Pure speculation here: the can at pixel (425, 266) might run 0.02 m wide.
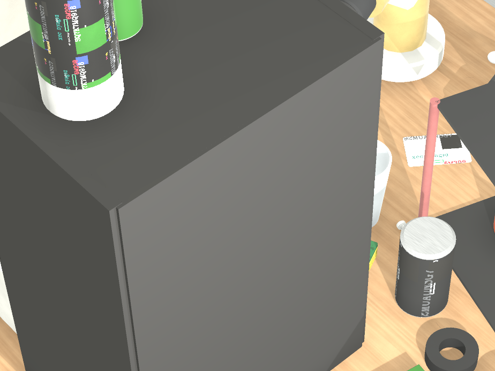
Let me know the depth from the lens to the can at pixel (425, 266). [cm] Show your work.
Real size ≈ 6.5 cm
Edges: (397, 263), (451, 270)
Size in pixels = √((451 − 397)² + (270 − 263)²) = 54 px
Focal length ≈ 1510 px
Distance = focal length × real size ÷ size in pixels = 1510 × 6.5 ÷ 54 = 181.8 cm
